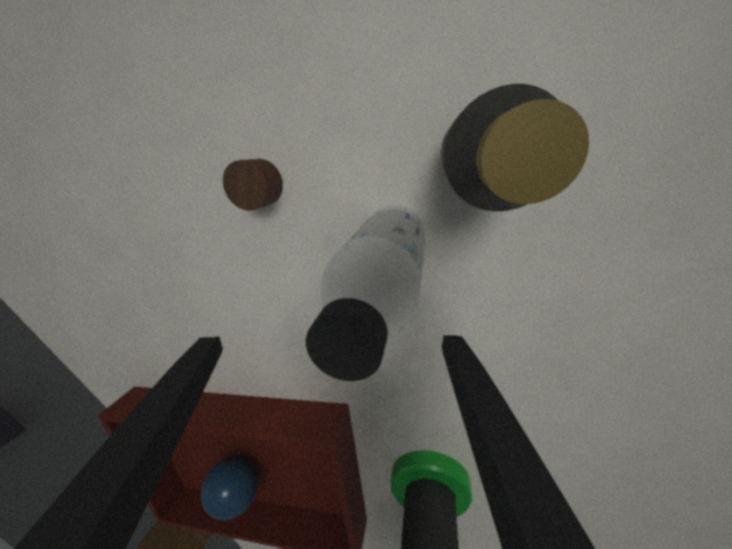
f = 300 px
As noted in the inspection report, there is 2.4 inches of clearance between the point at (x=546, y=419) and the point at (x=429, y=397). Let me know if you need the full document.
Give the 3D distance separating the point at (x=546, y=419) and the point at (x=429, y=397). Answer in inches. 2.4 inches
